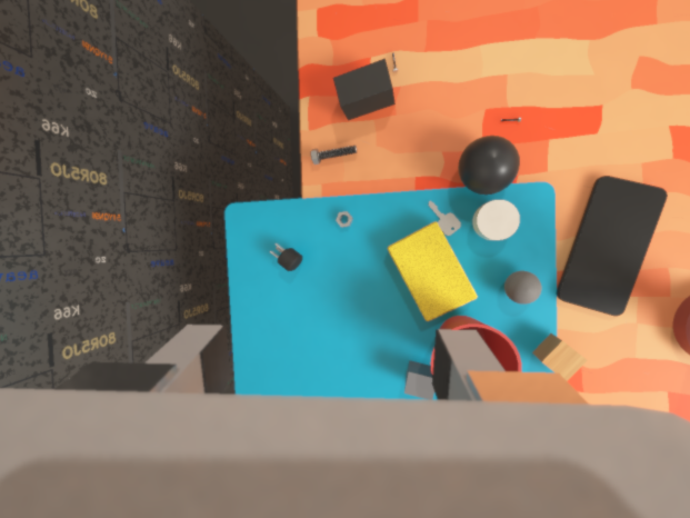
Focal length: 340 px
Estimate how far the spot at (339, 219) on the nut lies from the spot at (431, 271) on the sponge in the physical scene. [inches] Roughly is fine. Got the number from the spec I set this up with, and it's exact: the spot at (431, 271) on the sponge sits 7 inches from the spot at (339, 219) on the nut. 7 inches
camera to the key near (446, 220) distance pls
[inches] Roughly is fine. approx. 22 inches
